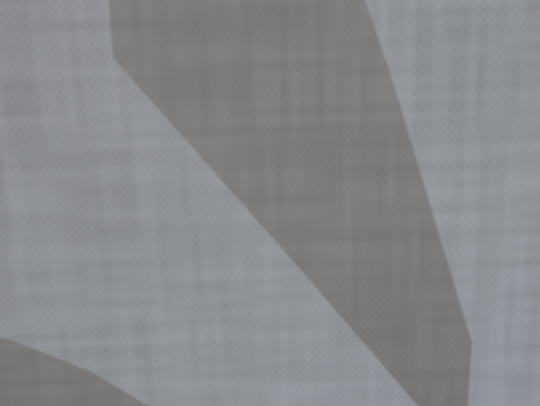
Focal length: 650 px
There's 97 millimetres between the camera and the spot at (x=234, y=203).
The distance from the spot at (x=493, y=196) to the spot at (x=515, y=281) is 14 millimetres.
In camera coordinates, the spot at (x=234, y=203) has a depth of 97 millimetres.
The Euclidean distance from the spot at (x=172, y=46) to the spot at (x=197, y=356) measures 47 millimetres.
